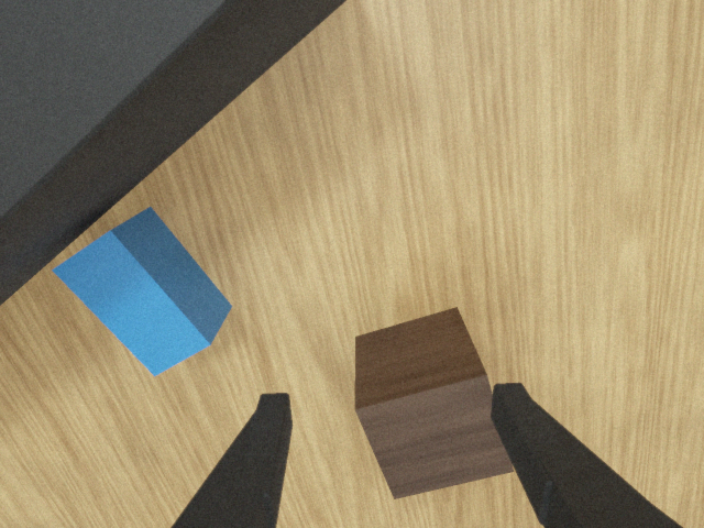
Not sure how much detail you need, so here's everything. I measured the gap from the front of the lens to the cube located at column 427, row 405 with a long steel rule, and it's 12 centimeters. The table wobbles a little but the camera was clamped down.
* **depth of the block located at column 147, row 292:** 12.2 centimeters
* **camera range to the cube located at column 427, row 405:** 12 centimeters
